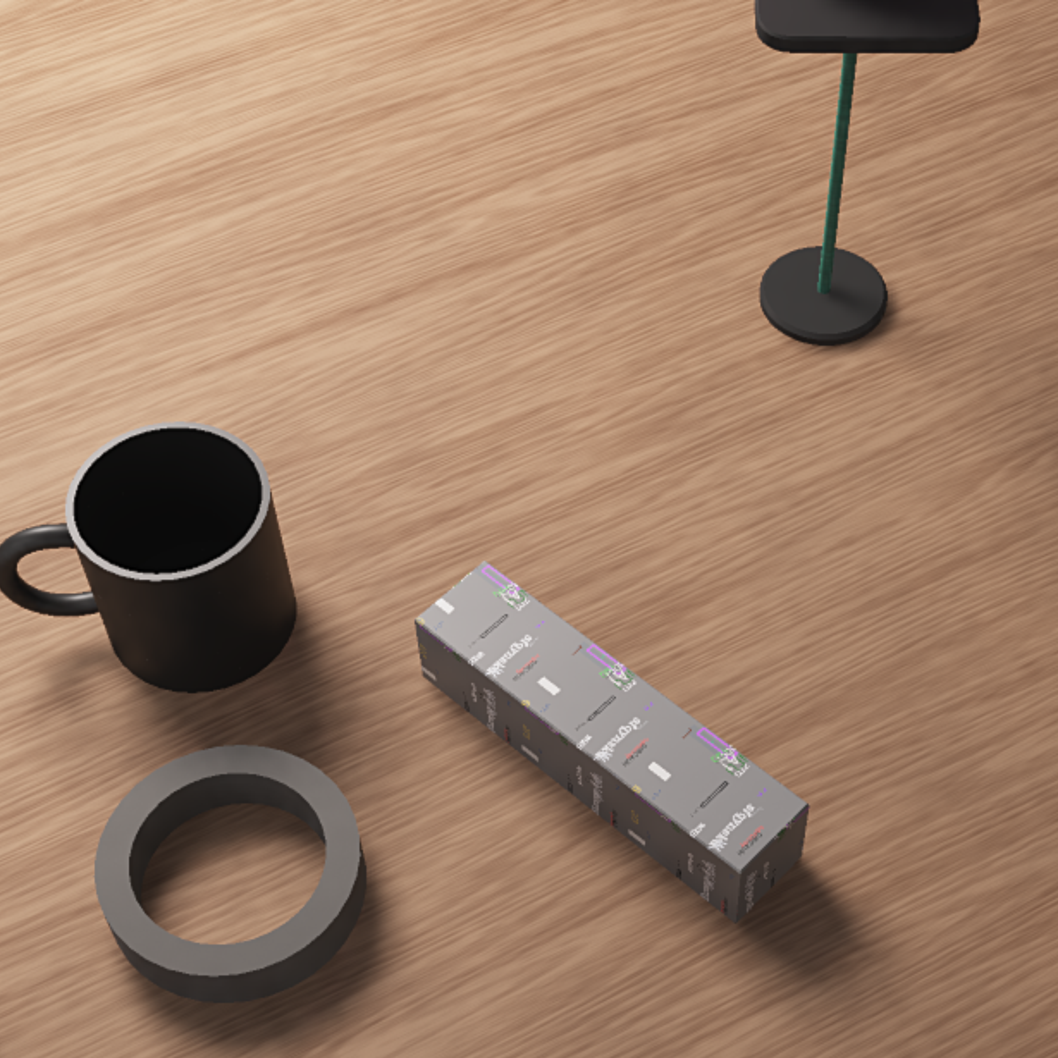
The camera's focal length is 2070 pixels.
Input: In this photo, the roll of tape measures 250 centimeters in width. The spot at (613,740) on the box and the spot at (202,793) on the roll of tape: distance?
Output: 17 centimeters
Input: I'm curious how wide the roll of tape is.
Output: About 10 centimeters, going by the photo. Is 250 centimeters a typo?
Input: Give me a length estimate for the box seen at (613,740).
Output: It comes to about 18 centimeters.
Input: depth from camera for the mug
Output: The depth is 90 centimeters.
